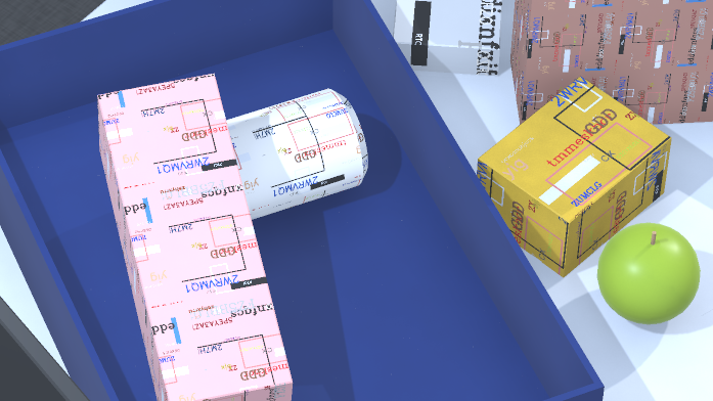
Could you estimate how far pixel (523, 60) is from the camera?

191 centimeters

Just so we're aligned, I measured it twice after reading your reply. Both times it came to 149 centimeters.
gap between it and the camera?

149 centimeters

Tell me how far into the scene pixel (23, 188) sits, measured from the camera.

148 centimeters

